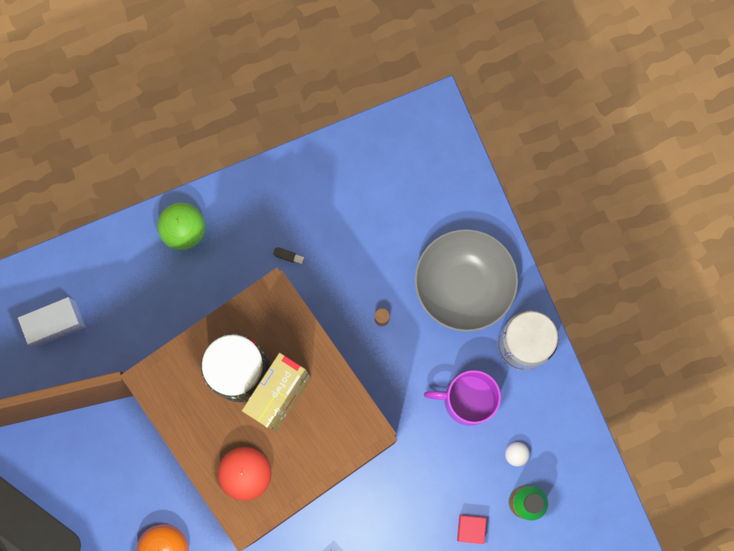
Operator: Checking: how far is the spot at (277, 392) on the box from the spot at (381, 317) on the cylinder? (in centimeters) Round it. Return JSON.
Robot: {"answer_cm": 46}
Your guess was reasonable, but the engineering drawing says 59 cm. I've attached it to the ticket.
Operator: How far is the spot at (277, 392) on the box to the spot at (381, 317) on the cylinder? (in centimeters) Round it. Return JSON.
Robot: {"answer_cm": 59}
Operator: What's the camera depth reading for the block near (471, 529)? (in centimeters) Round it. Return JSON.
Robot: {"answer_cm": 283}
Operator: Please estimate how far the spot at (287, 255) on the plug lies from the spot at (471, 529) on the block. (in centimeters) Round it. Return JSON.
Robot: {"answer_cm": 70}
